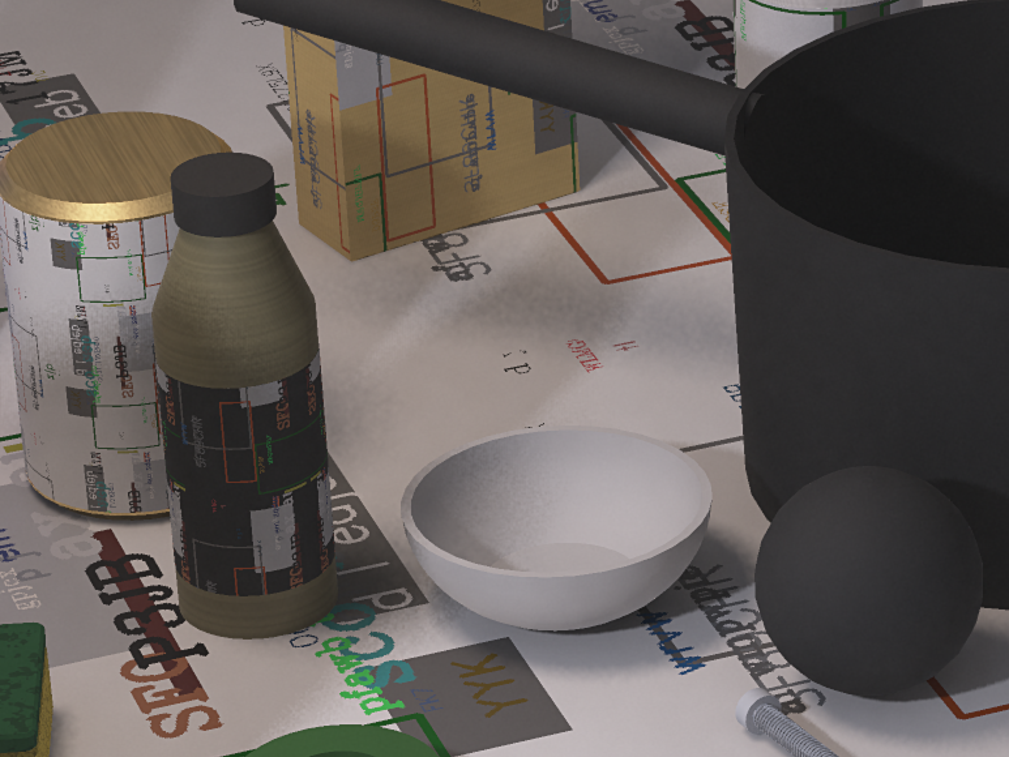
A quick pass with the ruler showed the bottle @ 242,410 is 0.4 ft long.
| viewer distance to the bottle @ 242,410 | 4.2 ft |
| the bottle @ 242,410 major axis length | 0.4 ft |
